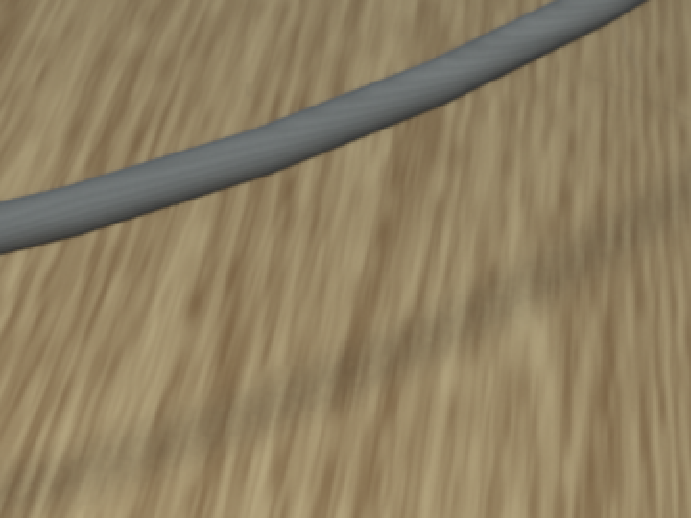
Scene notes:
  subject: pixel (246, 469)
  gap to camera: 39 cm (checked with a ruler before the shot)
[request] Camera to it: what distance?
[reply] 39 cm
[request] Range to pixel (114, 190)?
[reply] 17.8 cm
